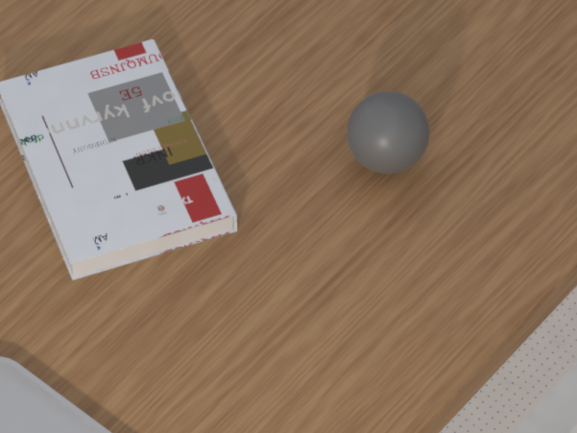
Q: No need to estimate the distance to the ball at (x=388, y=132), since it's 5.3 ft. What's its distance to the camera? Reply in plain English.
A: The camera is 5.3 ft from the ball at (x=388, y=132).
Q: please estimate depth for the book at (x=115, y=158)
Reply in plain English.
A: The depth is 5.4 ft.
